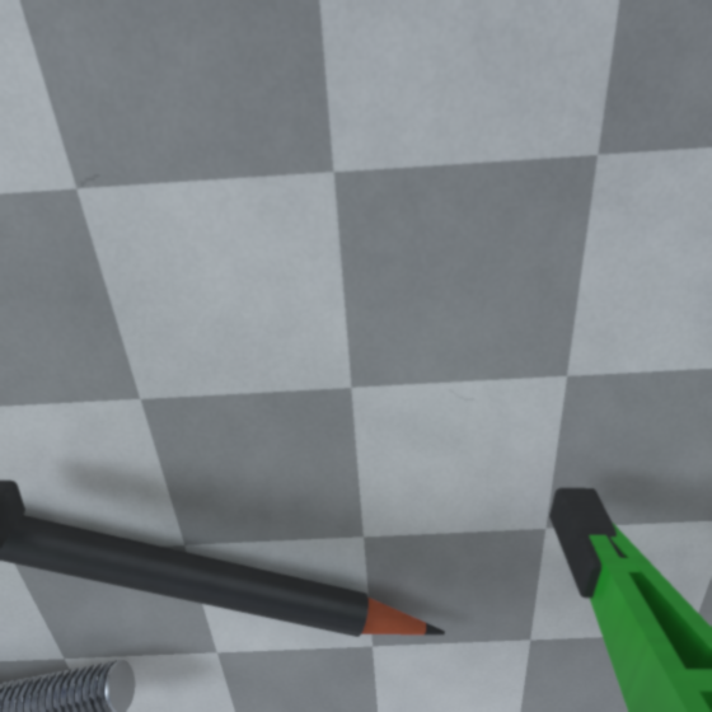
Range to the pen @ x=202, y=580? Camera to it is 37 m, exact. Roughly 0.127 m. The 37 m figure must have the wrong number or unit.
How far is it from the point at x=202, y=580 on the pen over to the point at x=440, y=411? 0.061 m
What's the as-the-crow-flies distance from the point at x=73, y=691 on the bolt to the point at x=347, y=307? 0.114 m
